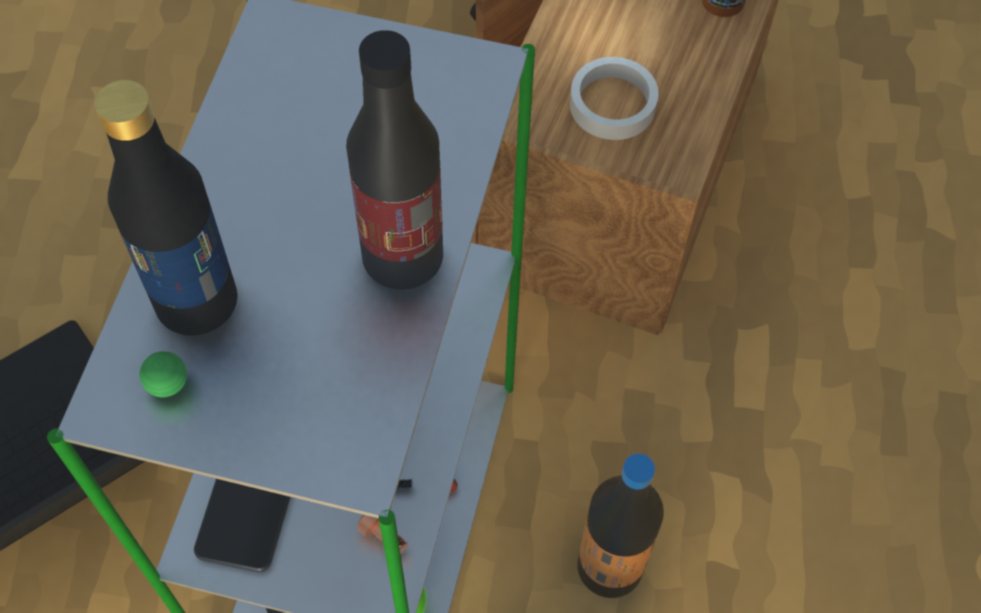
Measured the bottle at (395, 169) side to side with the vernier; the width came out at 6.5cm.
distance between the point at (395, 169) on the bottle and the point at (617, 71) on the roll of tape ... 77.7cm
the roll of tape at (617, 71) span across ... 10.4cm
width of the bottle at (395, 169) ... 6.5cm
